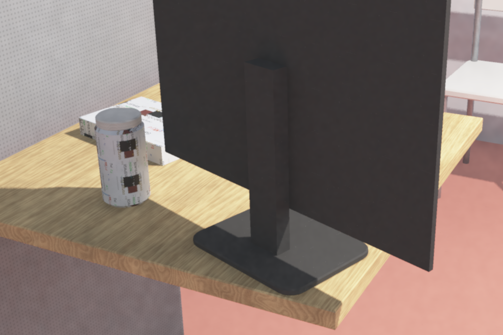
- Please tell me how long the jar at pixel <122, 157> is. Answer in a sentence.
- The overall length of the jar at pixel <122, 157> works out to 15.9 centimeters.
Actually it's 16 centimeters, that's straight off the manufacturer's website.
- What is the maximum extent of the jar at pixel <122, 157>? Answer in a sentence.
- Along its longest axis, the jar at pixel <122, 157> measures 16 centimeters.
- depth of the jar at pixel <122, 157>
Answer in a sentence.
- The range from the camera to the jar at pixel <122, 157> is 123.2 centimeters.
